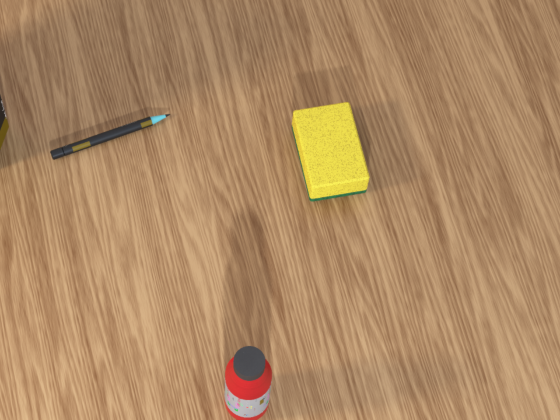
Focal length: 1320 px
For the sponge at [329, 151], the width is 0.07 meters.
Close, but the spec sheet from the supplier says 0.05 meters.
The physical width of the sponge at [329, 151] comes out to 0.05 meters.
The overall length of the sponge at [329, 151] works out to 0.08 meters.
